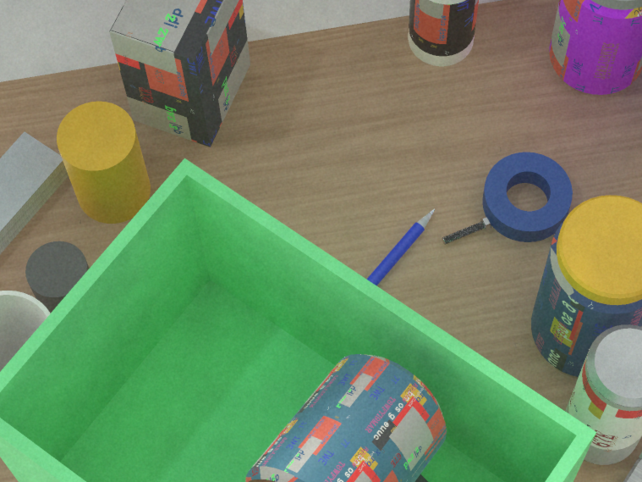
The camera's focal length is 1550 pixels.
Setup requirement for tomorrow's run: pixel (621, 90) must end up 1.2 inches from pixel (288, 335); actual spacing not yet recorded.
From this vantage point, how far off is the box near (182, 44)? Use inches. 41.2
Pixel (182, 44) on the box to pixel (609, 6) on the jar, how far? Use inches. 11.5
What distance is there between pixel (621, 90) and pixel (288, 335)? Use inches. 12.4
